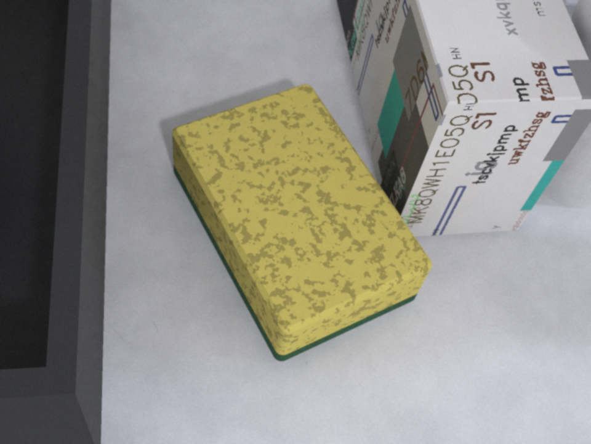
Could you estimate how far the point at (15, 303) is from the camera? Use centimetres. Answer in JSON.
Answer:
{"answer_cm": 32.6}
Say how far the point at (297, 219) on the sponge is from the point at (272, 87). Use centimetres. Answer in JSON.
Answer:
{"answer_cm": 10.6}
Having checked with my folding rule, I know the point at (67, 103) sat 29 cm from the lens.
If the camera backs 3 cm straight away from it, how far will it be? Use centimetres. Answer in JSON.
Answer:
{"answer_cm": 32}
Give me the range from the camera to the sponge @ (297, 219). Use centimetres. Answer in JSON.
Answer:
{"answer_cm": 32.4}
